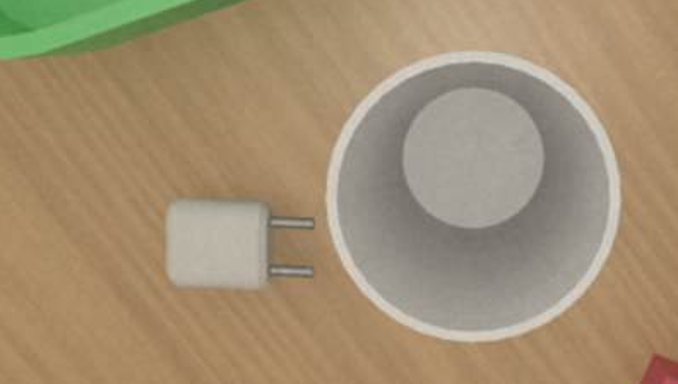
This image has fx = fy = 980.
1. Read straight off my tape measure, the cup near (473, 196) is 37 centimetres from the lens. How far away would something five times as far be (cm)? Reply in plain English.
It works out to 185 centimetres.
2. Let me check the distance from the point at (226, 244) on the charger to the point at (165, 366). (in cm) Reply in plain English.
As the crow flies, the point at (226, 244) on the charger to the point at (165, 366) is 7 centimetres.
